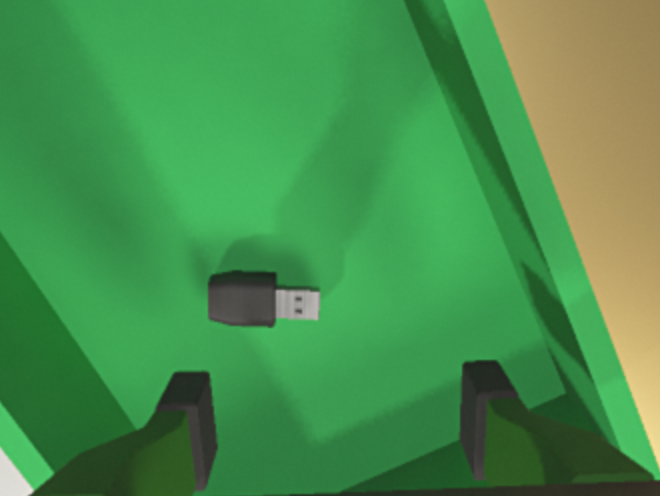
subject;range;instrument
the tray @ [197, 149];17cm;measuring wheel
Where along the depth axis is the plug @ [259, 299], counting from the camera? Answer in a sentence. That's 16.9cm.
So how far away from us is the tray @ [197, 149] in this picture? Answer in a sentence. It's 17cm away.
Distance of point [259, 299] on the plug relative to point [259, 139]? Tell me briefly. Straight line: 4.3cm.
